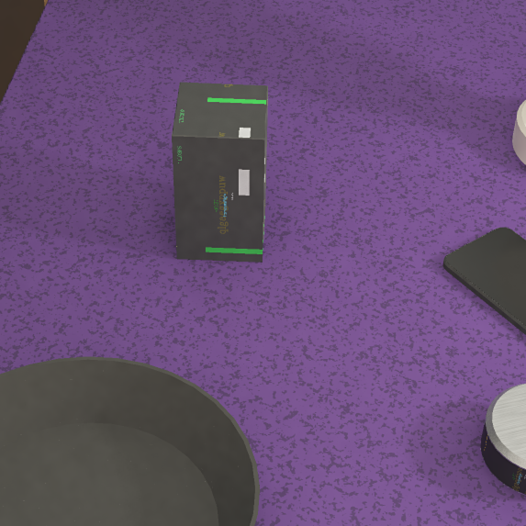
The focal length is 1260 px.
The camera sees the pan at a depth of 860 millimeters.
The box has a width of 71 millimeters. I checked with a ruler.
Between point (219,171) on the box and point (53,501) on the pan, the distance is 285 millimeters.
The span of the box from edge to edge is 71 millimeters.
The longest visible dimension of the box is 143 millimeters.
